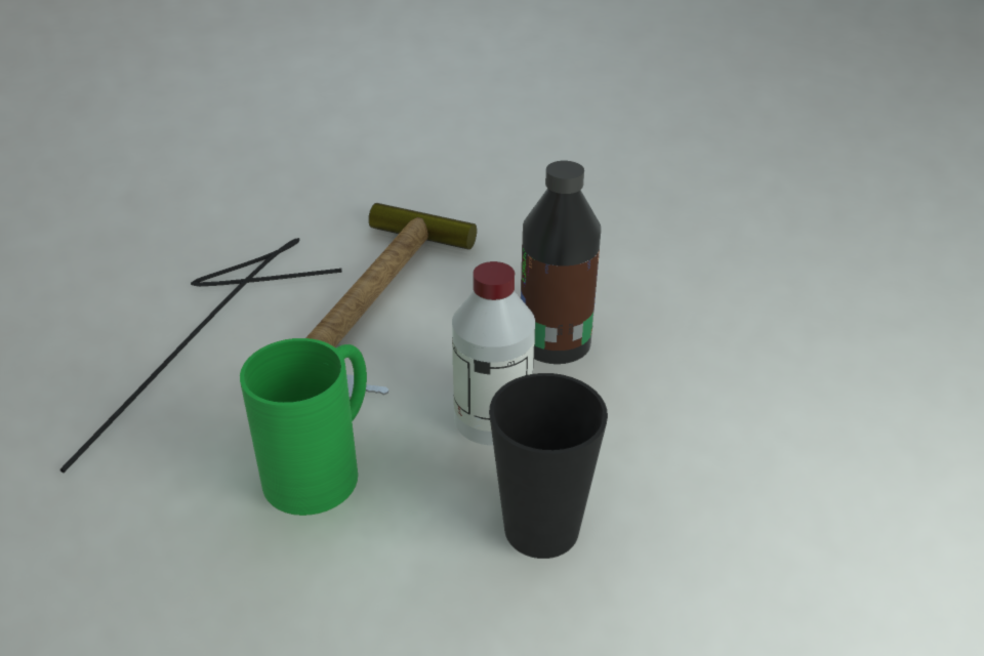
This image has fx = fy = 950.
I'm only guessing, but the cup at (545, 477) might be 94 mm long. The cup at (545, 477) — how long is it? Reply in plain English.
125 mm end to end.
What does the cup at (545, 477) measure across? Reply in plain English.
The cup at (545, 477): about 66 mm.
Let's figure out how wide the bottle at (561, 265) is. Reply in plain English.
That'd be about 61 mm.
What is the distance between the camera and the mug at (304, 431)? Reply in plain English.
It's roughly 633 mm from the lens.
